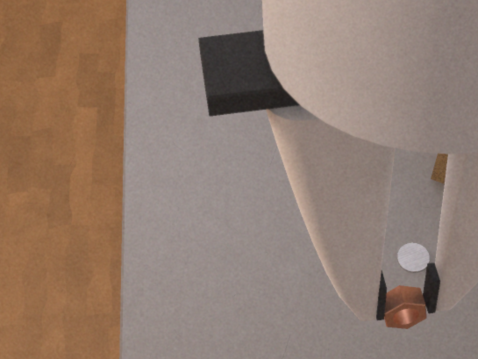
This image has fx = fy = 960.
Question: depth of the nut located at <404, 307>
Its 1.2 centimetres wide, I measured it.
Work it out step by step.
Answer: Actual size ~ 1.2 cm, as given
Opposite edges: (385, 305), (425, 309)
Size in the image = sqrt((425 - 385)**2 + (309 - 305)**2) = 40 px
Distance = focal length * actual size / size in the image = 960 * 1.2 / 40 = 28.8 cm
